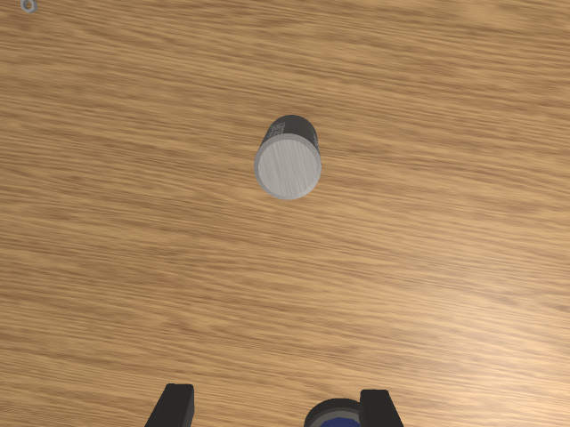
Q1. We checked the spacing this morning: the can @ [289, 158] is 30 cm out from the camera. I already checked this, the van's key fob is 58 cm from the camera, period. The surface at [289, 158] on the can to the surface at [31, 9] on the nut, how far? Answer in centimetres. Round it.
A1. around 24 cm

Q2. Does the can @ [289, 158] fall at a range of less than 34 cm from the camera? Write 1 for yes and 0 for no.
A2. 1

